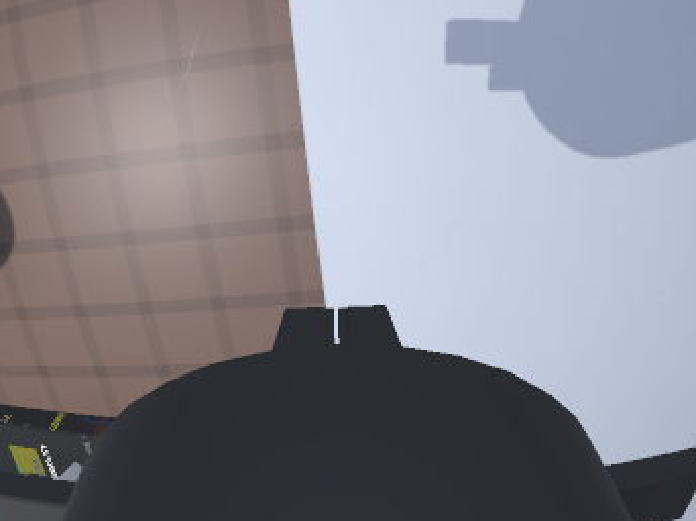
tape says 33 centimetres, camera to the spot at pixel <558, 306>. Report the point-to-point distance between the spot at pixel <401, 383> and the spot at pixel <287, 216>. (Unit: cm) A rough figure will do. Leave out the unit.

25

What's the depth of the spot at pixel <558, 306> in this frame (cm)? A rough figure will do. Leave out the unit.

33

